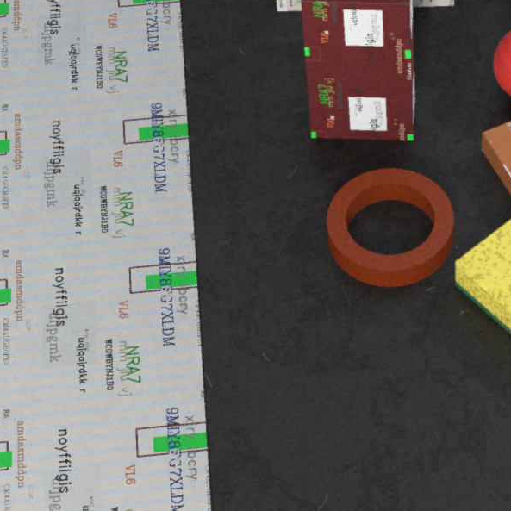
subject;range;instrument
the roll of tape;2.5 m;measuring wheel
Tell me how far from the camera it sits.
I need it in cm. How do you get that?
Depth = 250.0 cm (your figure)
Answer: 250.0 cm
